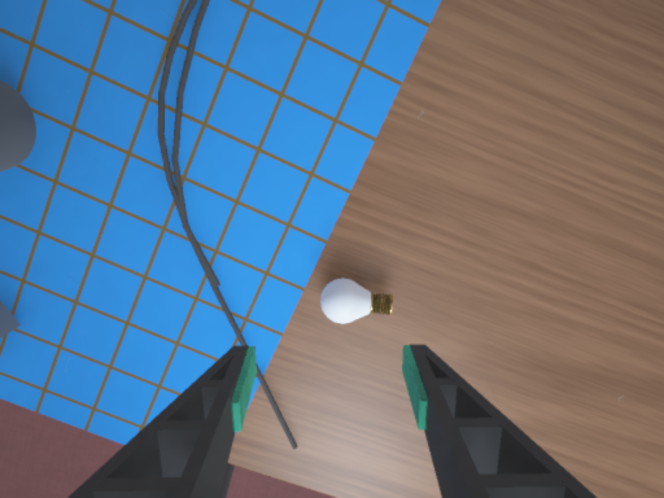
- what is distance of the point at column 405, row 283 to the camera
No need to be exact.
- 0.27 m
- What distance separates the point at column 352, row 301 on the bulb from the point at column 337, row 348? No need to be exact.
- 0.04 m
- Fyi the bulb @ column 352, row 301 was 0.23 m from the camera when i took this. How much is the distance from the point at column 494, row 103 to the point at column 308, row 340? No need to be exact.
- 0.15 m
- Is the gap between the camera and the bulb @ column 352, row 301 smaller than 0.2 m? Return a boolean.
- False
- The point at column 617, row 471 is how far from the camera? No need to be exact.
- 0.28 m
